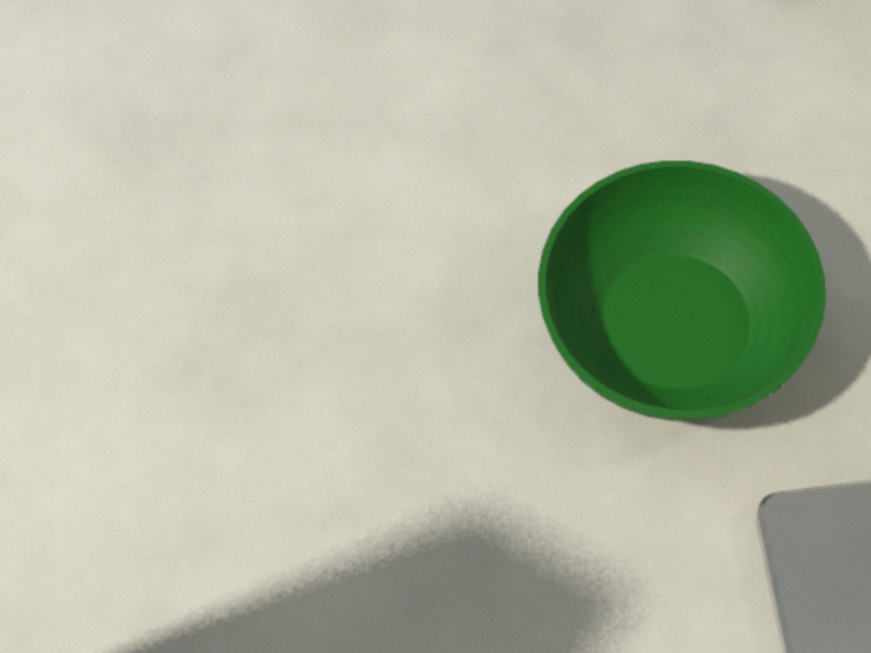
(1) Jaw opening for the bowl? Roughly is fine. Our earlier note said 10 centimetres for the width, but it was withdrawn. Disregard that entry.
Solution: 11 centimetres
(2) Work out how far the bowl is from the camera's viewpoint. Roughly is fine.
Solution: 90 centimetres
